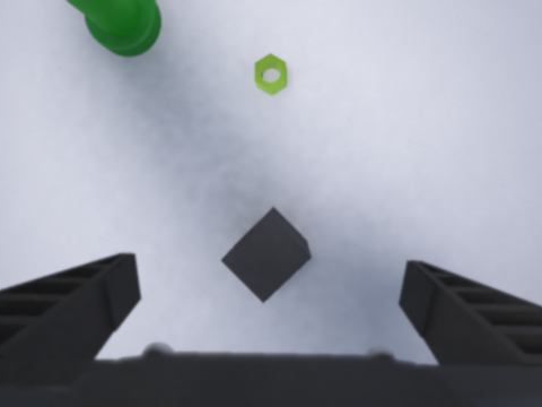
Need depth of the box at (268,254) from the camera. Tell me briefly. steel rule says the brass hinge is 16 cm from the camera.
Estimated at 27.6 cm.
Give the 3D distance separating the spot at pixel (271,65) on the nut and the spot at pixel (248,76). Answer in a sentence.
I get 3.3 cm.
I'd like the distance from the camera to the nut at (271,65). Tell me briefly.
33.1 cm, roughly.
